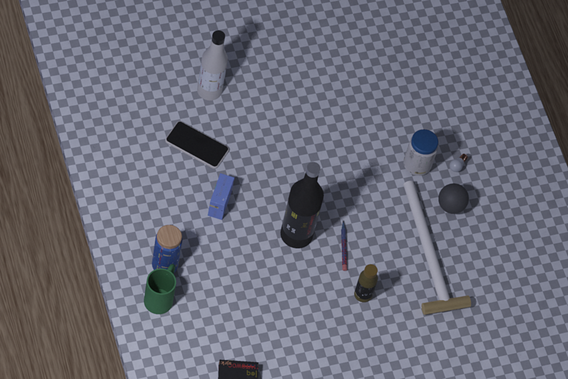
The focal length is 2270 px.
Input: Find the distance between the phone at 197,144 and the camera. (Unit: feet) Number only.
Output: 17.4
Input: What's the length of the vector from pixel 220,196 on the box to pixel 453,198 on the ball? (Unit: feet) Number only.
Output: 1.8
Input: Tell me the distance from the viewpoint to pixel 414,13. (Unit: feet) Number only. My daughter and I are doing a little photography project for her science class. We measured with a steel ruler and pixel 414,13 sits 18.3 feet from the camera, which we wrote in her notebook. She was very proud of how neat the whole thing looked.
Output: 18.3
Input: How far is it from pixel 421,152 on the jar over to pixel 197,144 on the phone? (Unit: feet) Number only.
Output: 1.7
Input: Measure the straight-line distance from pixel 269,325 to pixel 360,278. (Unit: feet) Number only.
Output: 0.8
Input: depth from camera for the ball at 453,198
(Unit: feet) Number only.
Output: 17.2
